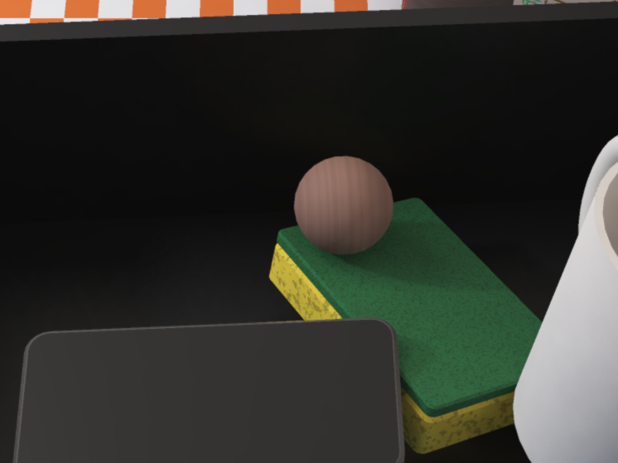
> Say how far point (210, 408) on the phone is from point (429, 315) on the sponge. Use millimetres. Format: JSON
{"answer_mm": 99}
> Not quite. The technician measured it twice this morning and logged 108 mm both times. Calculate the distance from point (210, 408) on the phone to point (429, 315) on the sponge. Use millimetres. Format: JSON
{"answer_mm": 108}
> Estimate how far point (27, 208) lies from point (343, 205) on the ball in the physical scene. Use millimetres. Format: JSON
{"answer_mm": 178}
